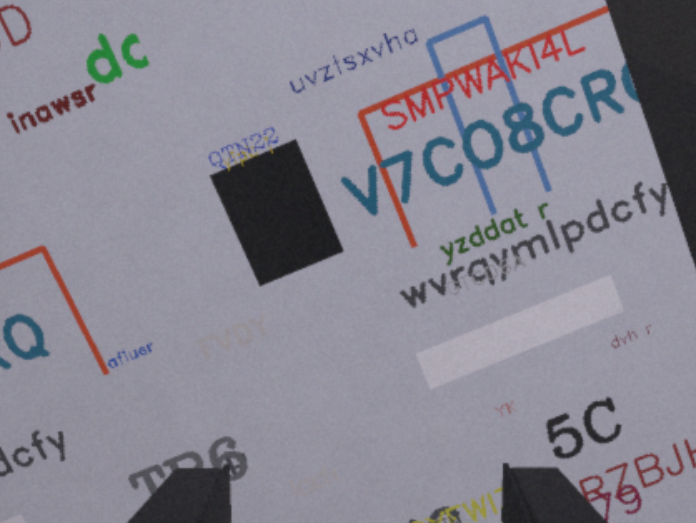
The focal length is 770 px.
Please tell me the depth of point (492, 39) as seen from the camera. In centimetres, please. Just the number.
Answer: 18.6
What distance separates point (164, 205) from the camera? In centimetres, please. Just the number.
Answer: 19.3
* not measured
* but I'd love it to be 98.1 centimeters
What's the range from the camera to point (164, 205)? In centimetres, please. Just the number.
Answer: 19.3
